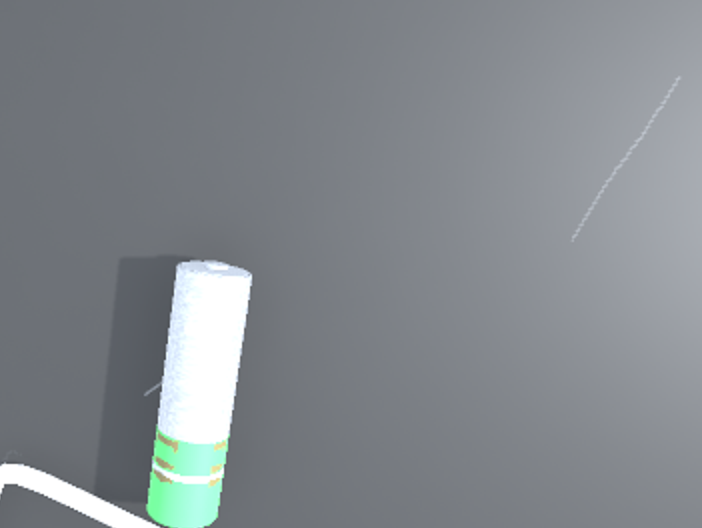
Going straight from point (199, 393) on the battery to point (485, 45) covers 10.9 cm.
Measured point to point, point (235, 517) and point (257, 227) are 8 cm apart.
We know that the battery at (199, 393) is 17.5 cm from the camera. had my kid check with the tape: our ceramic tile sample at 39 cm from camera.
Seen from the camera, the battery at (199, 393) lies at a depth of 17.5 cm.
